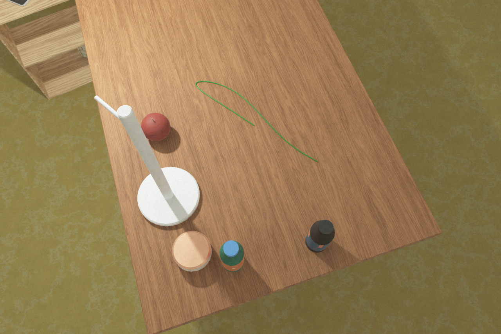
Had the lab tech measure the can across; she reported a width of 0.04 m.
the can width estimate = 0.04 m.
